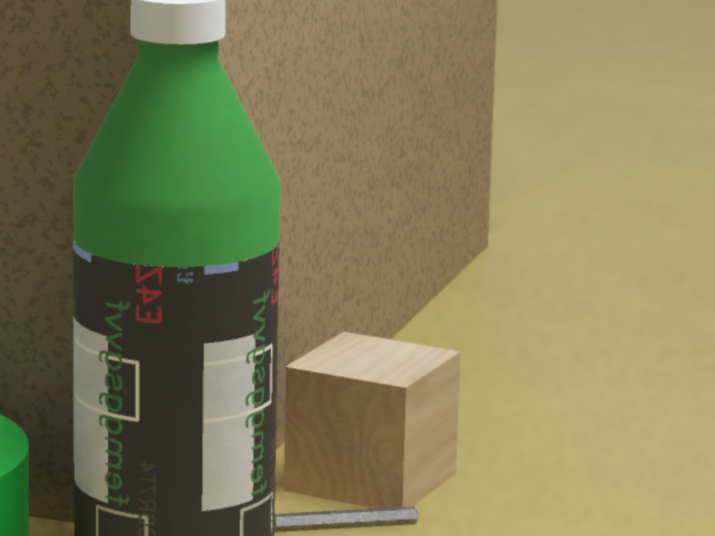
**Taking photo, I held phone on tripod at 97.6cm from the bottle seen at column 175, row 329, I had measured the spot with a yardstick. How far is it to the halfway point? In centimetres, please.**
48.8

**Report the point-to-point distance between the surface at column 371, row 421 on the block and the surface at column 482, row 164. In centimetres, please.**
33.7

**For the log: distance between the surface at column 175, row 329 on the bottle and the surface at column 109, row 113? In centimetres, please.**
7.3

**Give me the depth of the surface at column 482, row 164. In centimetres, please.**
141.3

